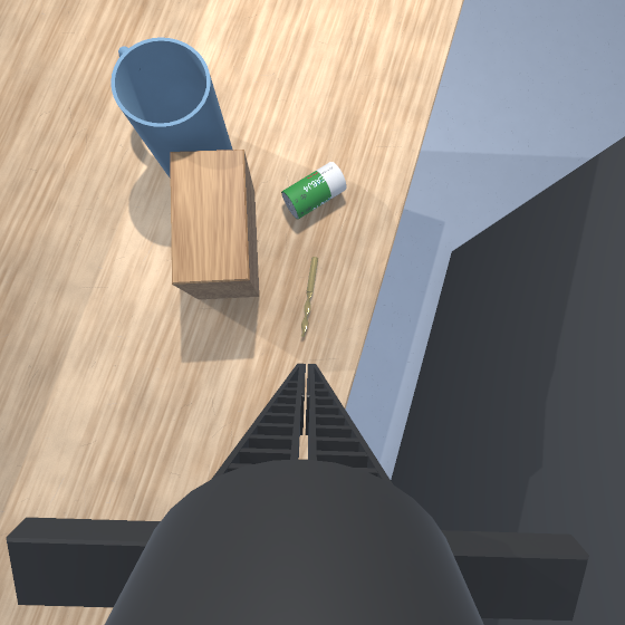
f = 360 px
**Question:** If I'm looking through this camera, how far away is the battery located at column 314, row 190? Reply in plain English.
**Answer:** It's 360 mm away.

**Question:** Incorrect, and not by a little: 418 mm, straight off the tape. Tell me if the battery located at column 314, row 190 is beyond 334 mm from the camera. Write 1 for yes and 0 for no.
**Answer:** 1

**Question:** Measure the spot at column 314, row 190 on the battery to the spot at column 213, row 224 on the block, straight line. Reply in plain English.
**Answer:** I get 135 mm.

